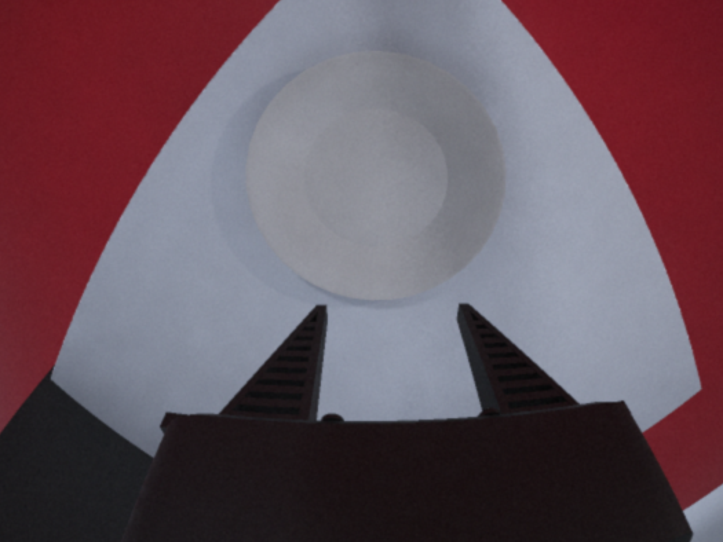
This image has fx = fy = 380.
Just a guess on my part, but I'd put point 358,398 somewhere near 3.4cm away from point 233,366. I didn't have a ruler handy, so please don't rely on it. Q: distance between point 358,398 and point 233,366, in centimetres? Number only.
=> 14.9
